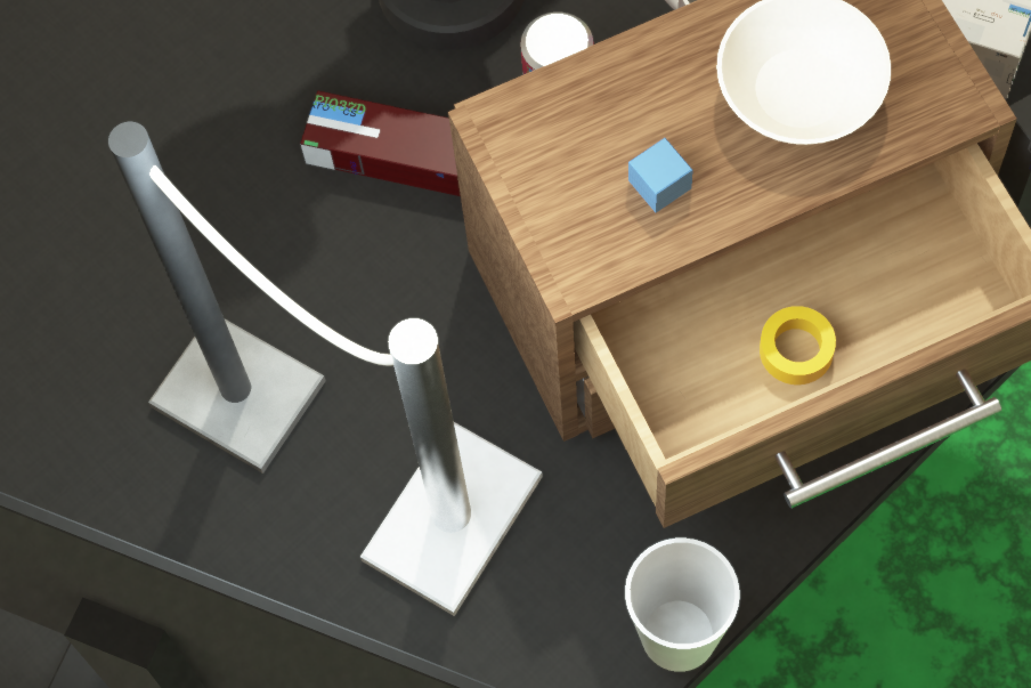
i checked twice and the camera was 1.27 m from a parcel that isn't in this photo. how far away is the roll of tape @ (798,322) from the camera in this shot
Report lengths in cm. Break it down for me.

Physical size: about 5.1 cm
Edge pixels: (760, 345), (835, 345)
Apparent size = 835 - 760 = 75 px
Focal length: about 2300 px
Distance from the camera = focal length * physical size / apparent size = 2300 * 5.1 / 75 = 156.4 cm
